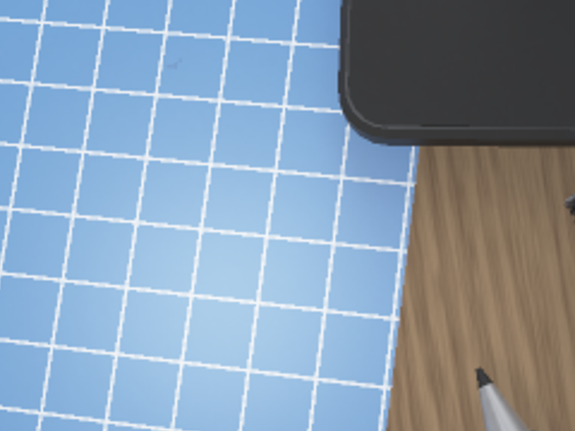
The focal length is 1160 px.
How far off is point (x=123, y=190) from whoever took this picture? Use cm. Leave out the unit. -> 22.7
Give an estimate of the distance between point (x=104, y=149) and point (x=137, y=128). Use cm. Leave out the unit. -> 0.8
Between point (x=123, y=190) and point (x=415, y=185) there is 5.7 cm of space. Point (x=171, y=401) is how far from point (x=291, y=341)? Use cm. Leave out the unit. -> 2.5
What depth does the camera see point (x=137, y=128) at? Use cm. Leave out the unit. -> 23.1
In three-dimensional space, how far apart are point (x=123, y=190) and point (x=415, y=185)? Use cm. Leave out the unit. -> 5.7
